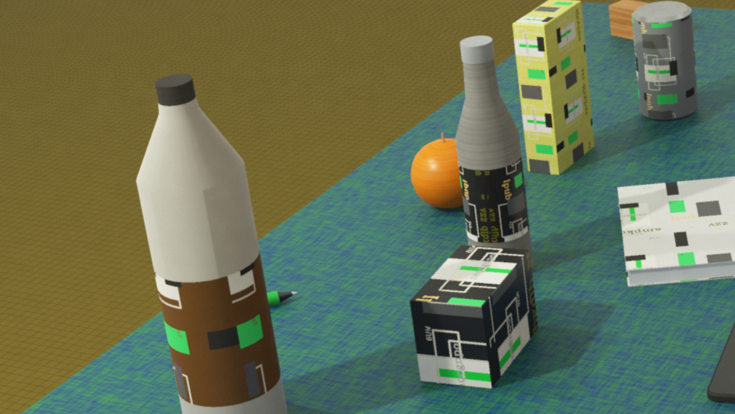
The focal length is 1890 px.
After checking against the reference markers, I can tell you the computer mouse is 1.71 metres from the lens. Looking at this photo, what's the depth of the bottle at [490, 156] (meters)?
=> Around 1.75 metres
